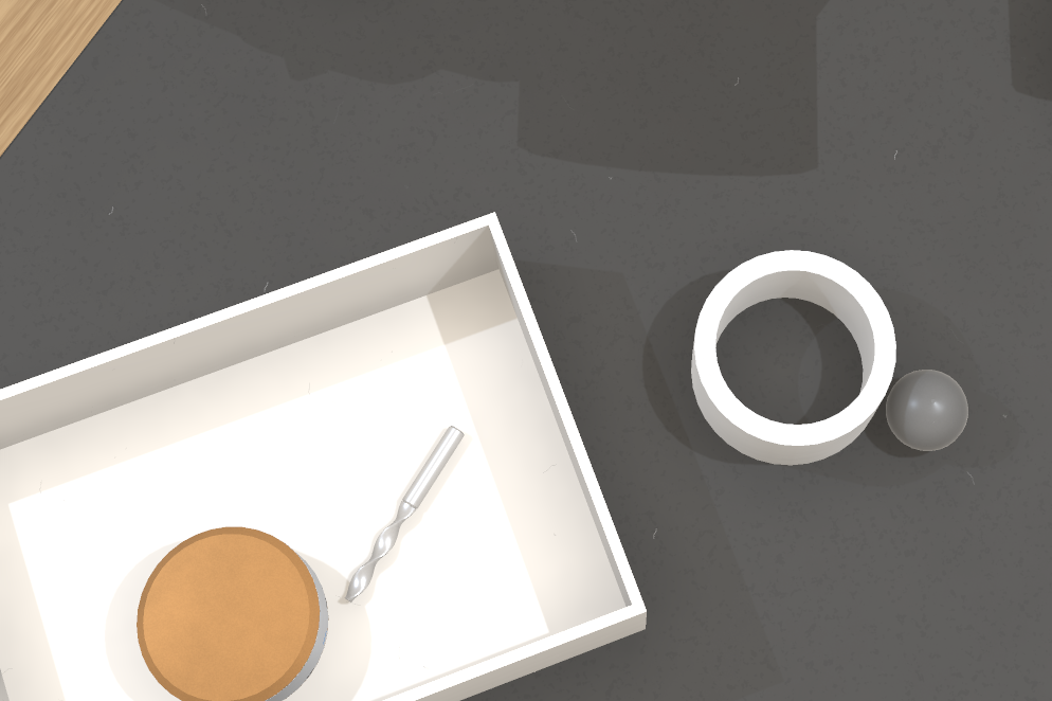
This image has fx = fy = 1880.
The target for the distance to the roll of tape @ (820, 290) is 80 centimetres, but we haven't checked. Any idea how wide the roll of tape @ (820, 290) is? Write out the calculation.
Distance from the camera ≈ 89.6 cm
Edges: (695, 333), (890, 382)
Apparent span = √((890 − 695)² + (382 − 333)²) = 201 px
True span = distance from the camera × apparent span ÷ focal length = 89.6 × 201 ÷ 1880 = 9.6 cm
